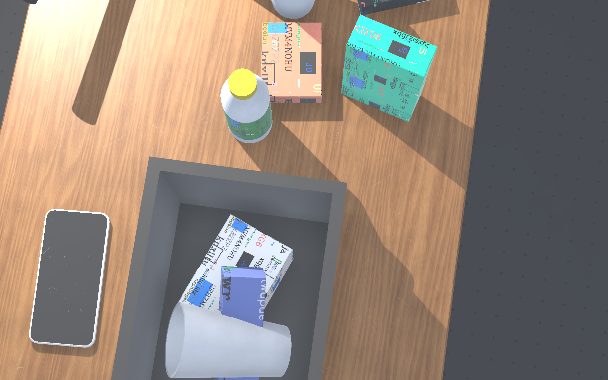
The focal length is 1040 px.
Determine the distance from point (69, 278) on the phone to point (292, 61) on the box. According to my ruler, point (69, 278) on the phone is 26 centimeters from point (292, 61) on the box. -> 26 centimeters
